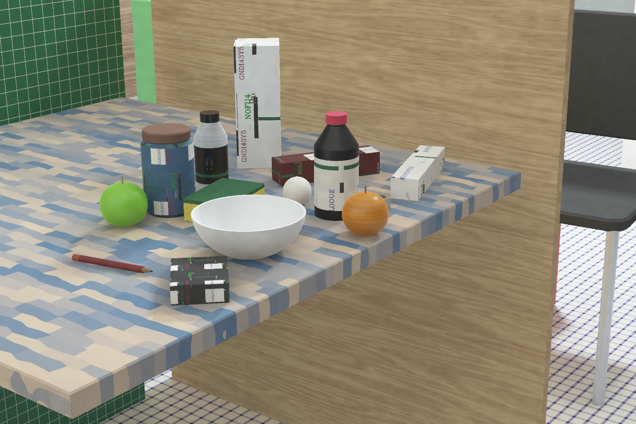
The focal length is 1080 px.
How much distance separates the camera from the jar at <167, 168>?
Approx. 152.2 centimetres.

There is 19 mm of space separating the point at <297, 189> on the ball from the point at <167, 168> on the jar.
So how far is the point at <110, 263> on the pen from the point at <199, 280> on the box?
Approx. 16.4 centimetres.

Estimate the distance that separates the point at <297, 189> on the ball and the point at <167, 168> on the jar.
19 mm can't be right. It looks like about 19.3 centimetres.

